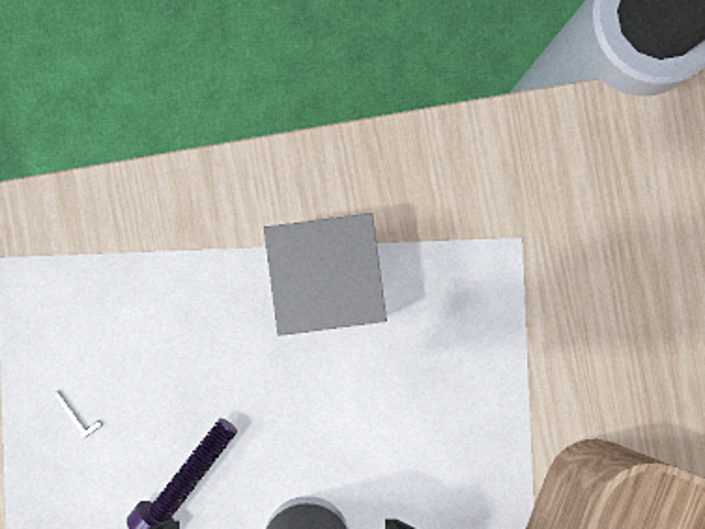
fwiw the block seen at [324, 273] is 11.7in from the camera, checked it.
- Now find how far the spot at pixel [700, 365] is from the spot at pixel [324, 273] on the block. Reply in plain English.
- I get 10.8in.
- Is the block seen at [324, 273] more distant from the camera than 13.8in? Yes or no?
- No
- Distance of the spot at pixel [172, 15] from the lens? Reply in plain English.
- That's 52.1in.
